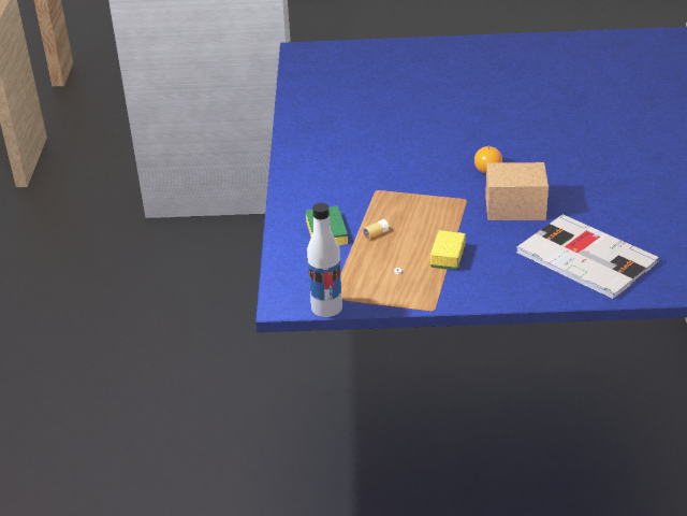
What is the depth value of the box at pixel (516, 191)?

2.41 metres.

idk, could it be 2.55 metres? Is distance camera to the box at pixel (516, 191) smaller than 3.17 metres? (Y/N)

Y.

